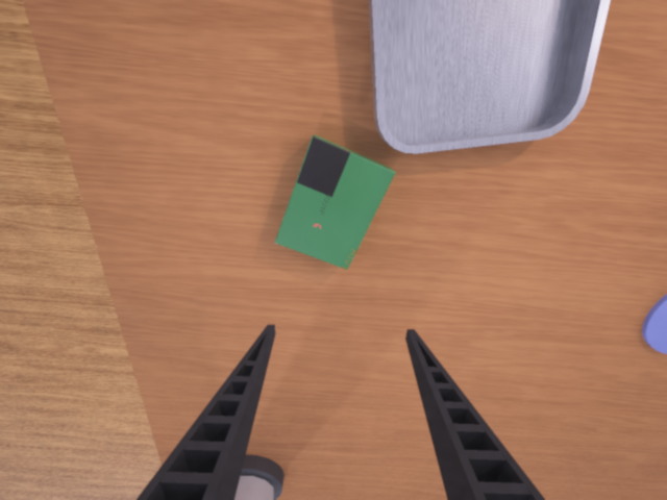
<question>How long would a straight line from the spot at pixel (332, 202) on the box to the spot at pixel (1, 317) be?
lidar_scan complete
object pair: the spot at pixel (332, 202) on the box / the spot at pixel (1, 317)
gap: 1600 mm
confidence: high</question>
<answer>A string stretched from the spot at pixel (332, 202) on the box to the spot at pixel (1, 317) would measure 1600 mm.</answer>
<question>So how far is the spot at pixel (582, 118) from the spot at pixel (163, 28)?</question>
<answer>As the crow flies, the spot at pixel (582, 118) to the spot at pixel (163, 28) is 304 mm.</answer>
